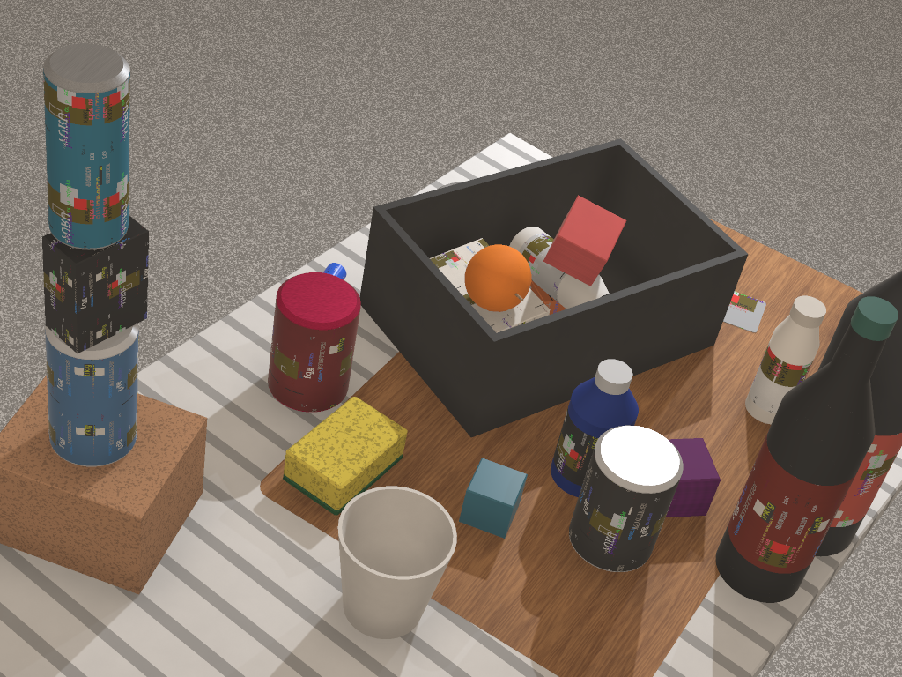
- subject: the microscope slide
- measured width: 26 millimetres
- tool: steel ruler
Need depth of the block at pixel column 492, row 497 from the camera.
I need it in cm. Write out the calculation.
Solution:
Physical size ≈ 4.5 cm
Endpoints: (467, 488), (517, 507)
Size in the image = √((517 - 467)² + (507 - 488)²) = 53 px
Focal length ≈ 1480 px
Distance = focal length × physical size / size in the image = 1480 × 4.5 / 53 = 125.7 cm
